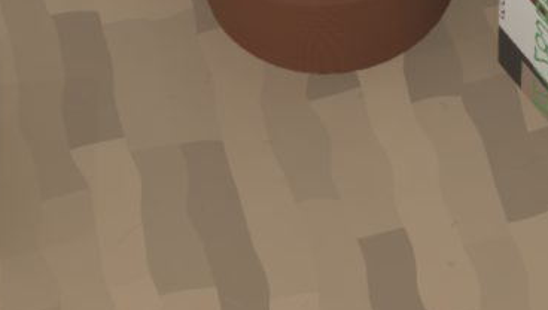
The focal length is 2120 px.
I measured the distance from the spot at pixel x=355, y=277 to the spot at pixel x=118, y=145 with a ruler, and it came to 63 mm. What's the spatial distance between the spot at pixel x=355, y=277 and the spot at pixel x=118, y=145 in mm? 63
